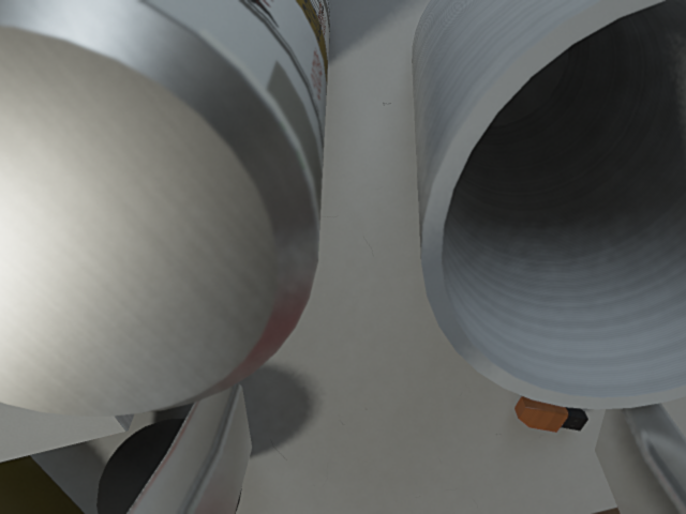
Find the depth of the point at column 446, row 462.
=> 284 millimeters.
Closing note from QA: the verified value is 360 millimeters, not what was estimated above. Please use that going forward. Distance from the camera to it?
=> 360 millimeters.
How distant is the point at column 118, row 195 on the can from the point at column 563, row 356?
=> 108 millimeters.
